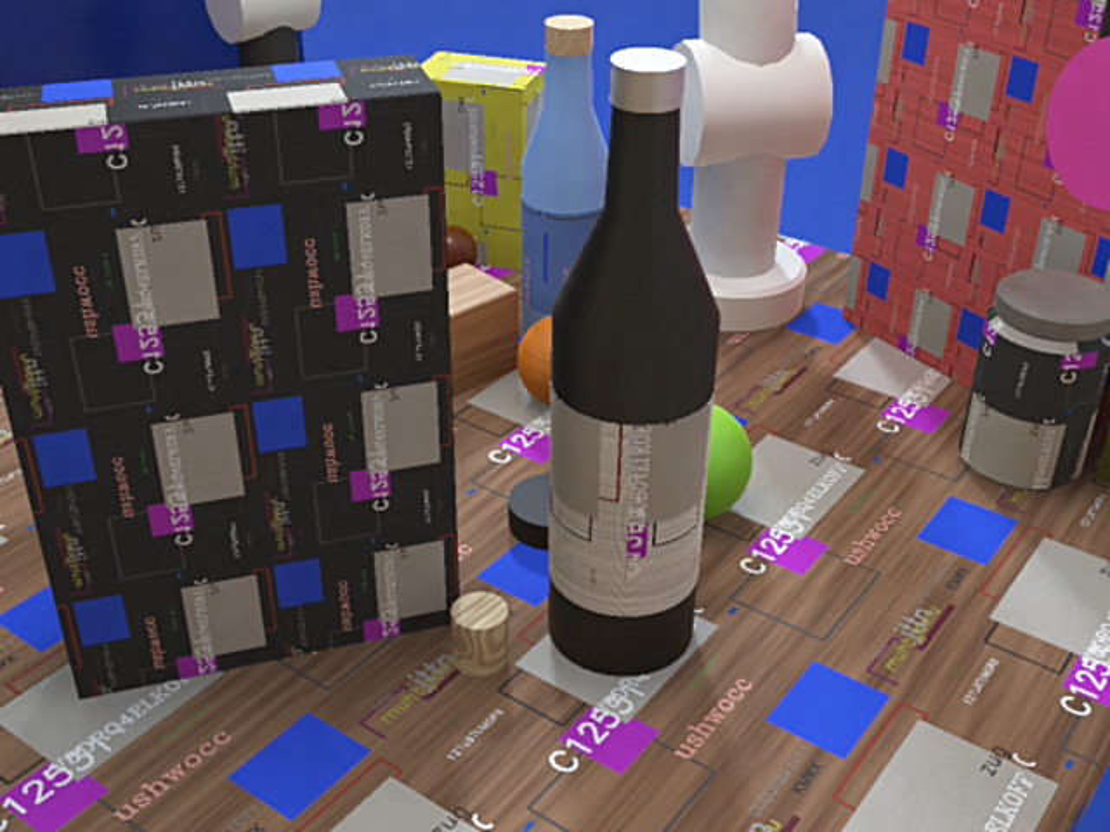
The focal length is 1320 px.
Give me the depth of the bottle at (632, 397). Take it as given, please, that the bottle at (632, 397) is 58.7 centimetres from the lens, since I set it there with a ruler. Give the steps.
Depth ≈ 58.7 cm (given)
No estimate is needed, so the answer is 58.7 cm.
